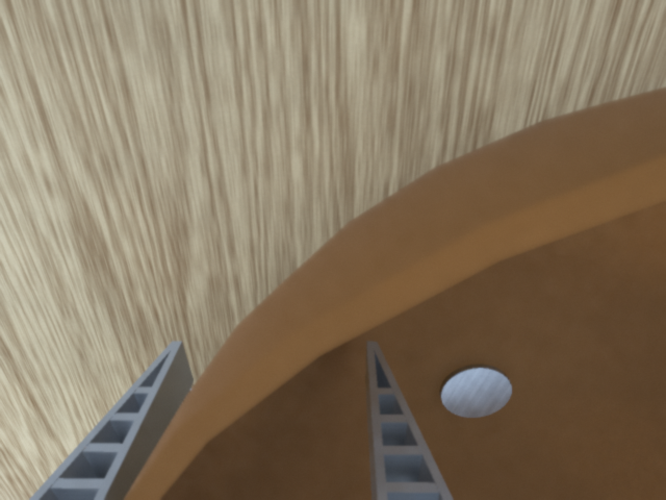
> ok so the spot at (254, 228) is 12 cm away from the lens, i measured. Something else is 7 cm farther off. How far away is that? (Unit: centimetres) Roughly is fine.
19 cm
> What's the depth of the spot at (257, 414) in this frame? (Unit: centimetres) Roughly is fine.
~10 cm
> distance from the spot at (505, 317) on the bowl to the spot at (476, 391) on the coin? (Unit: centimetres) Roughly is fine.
~3 cm
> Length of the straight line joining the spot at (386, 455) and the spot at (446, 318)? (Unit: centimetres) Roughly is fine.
~6 cm
